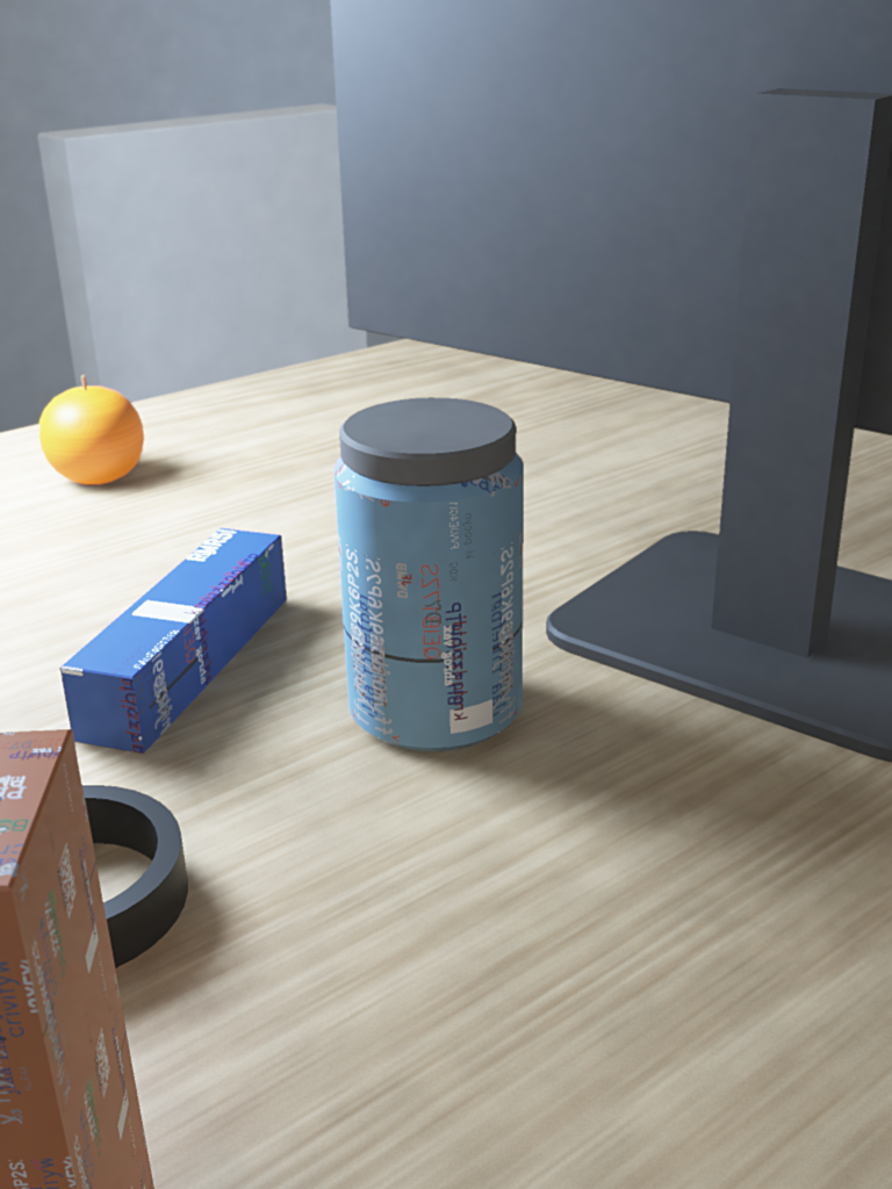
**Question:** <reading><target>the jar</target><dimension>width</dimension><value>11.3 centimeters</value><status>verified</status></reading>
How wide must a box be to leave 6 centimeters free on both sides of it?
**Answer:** 23.3 centimeters

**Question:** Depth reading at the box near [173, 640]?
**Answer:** 85.1 centimeters

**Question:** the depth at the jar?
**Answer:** 76.1 centimeters

